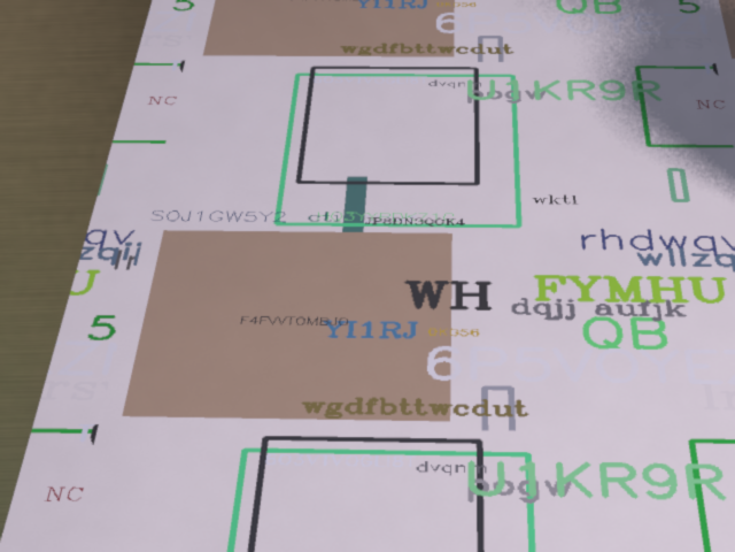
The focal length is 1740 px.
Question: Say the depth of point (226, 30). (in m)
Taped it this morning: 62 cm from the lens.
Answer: 0.62

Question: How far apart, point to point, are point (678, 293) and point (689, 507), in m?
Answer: 0.085

